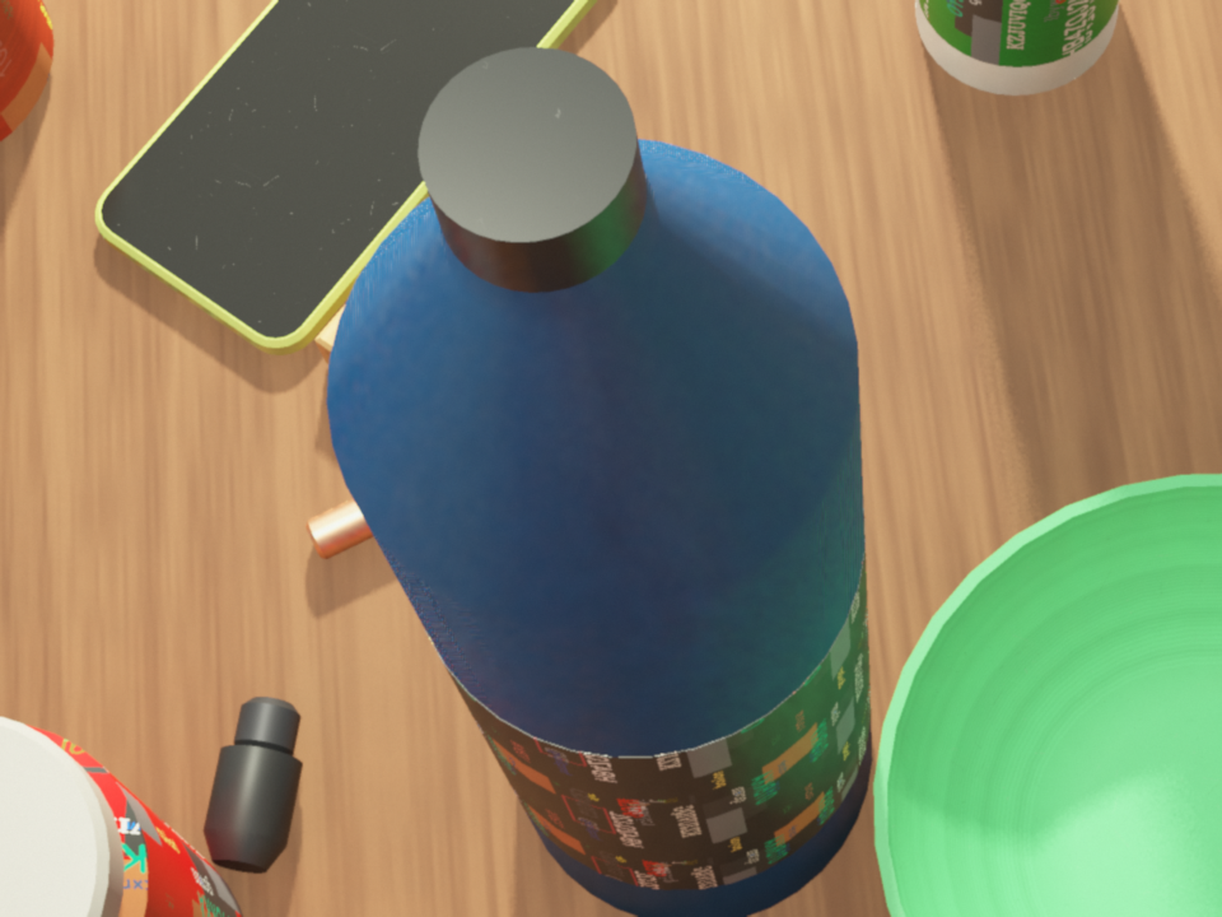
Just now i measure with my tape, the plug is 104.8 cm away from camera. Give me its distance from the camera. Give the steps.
Distance = 104.8 cm (given)
There's nothing to calculate: the depth is 104.8 cm.
